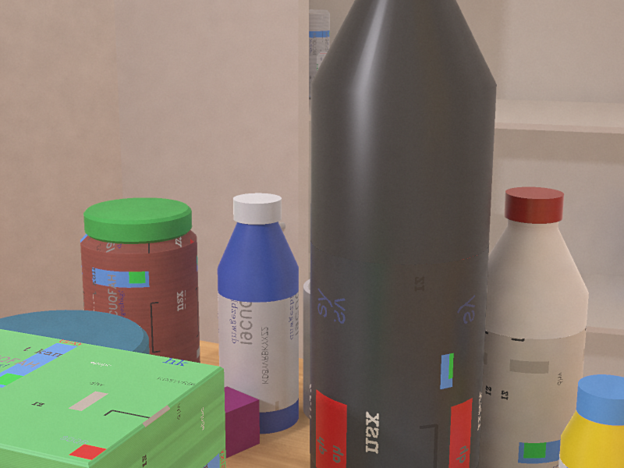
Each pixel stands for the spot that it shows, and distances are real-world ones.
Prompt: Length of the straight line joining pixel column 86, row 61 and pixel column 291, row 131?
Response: Roughly 191 cm

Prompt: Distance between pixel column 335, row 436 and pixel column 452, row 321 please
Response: Roughly 8.2 cm

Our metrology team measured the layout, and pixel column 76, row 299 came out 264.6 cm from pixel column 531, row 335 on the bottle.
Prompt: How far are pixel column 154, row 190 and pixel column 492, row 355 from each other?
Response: Roughly 94 cm

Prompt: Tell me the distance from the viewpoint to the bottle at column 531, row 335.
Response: Roughly 51.8 cm

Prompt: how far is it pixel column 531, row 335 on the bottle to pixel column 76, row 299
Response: 264.6 cm

